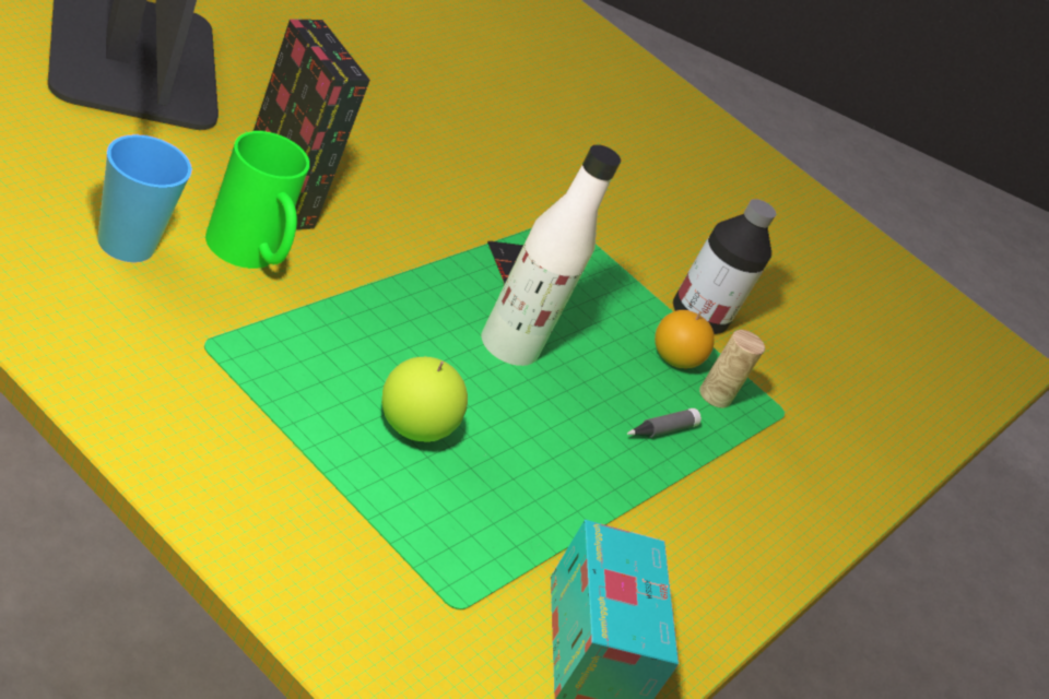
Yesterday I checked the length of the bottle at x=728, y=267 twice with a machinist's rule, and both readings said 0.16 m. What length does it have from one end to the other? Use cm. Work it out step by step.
True size = 16.0 cm (your figure)
There's nothing to calculate: the length is 16.0 cm.
